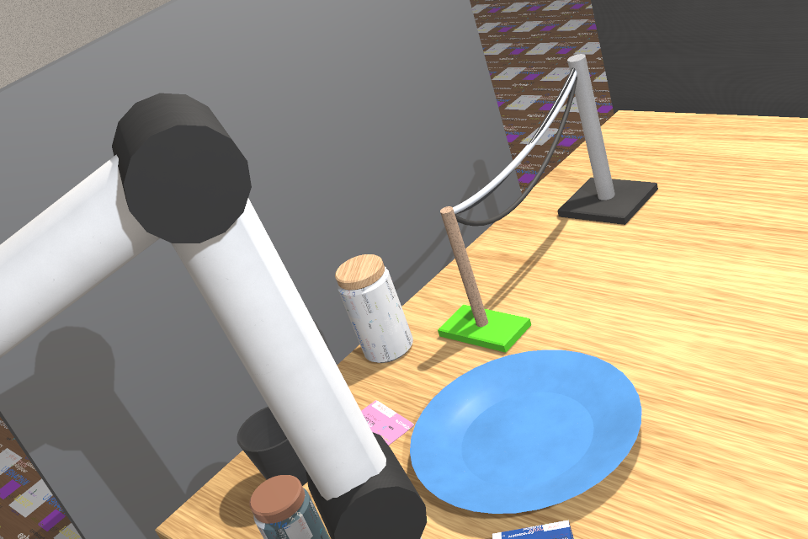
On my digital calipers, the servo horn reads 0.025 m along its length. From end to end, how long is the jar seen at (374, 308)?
0.15 m

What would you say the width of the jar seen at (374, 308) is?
0.07 m

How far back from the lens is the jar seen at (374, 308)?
1.25 m

